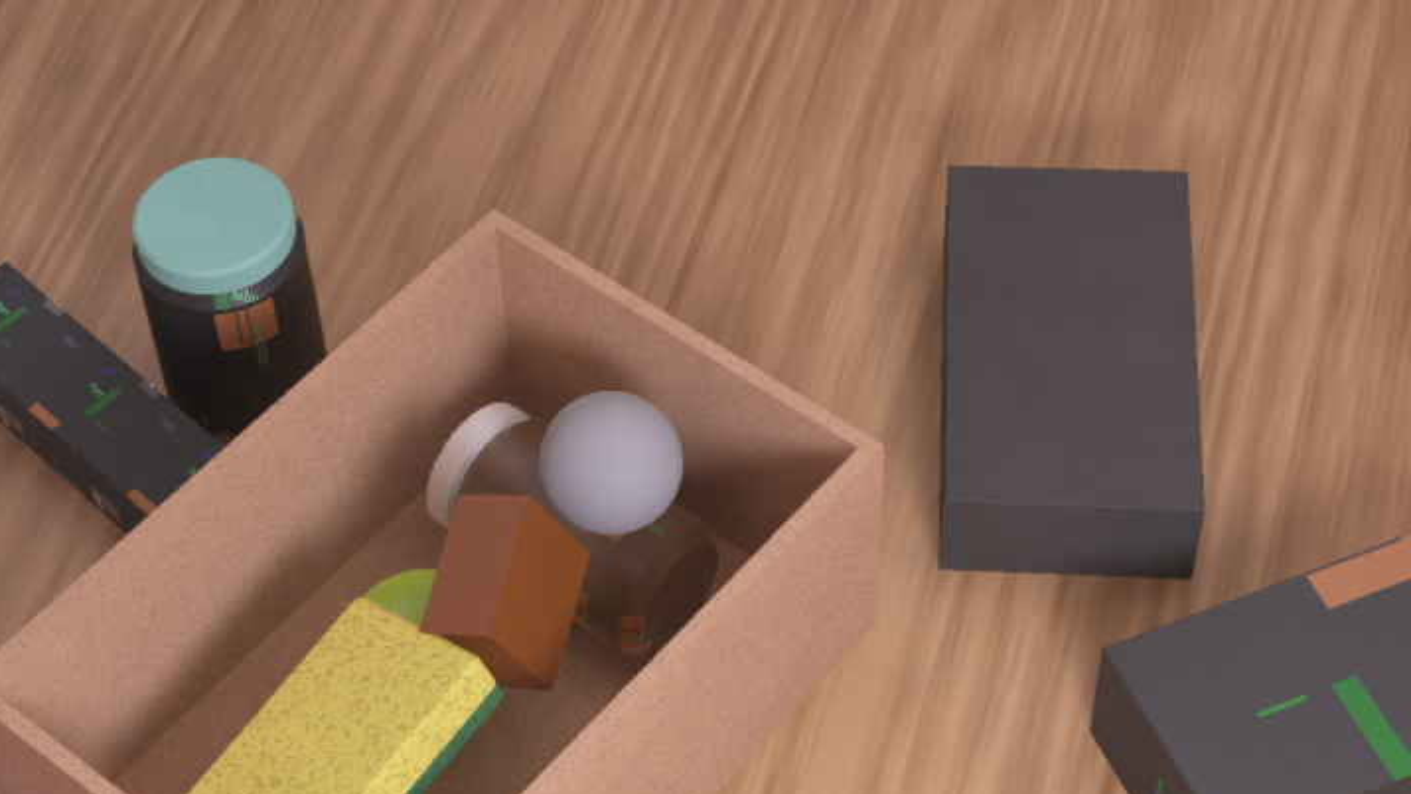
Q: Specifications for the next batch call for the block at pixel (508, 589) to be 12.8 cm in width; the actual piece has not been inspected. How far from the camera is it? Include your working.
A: True size ≈ 5.6 cm
Opposite edges: (437, 571), (572, 607)
Size in pixels = sqrt((572 - 437)^2 + (607 - 571)^2) = 140 px
Focal length ≈ 3000 px
Depth = focal length * true size / size in pixels = 3000 * 5.6 / 140 = 120.0 cm
